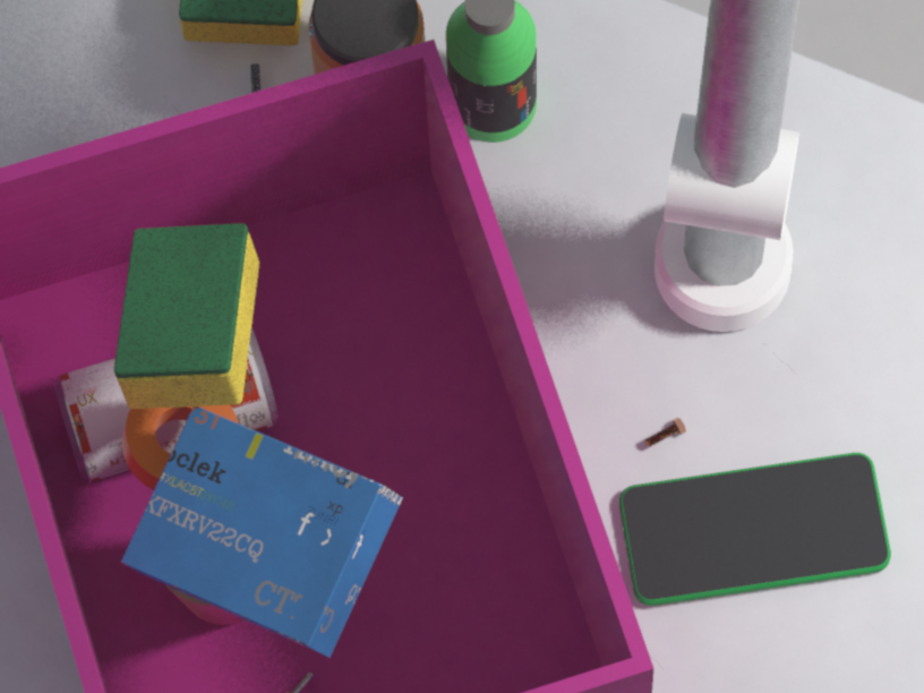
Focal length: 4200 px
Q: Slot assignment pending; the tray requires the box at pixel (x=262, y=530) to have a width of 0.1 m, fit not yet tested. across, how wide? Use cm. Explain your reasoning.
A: Depth ≈ 236.9 cm
Edge pixels: (158, 483), (366, 575)
Size in pixels = √((366 − 158)² + (575 − 483)²) = 227 px
Actual size = depth × size in pixels / focal length = 236.9 × 227 / 4200 = 12.8 cm
